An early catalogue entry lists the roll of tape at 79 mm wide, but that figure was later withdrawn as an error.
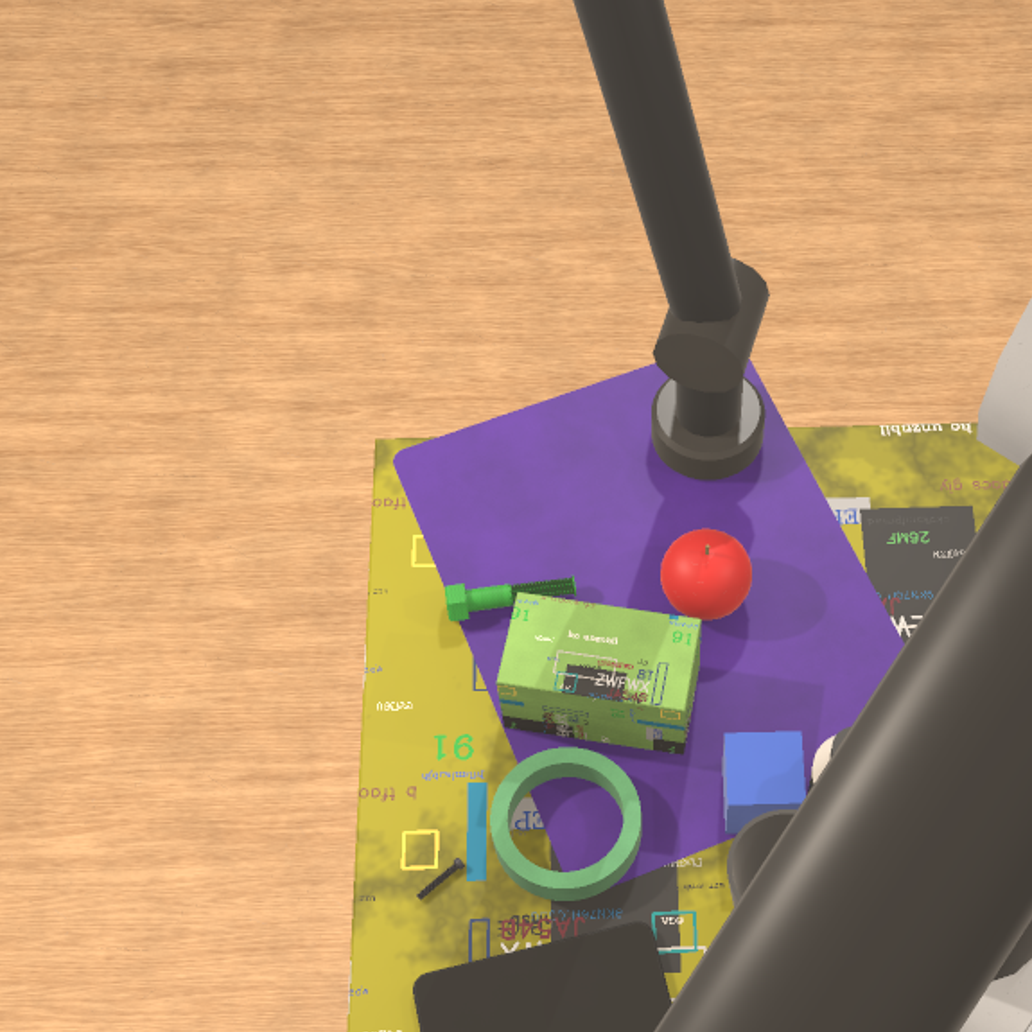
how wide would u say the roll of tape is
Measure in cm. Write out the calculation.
Depth ≈ 120.7 cm
Endpoints: (490, 823), (639, 823)
Apparent size = 639 − 490 = 149 px
Focal length ≈ 1850 px
Physical size = depth × apparent size / focal length = 120.7 × 149 / 1850 = 9.7 cm
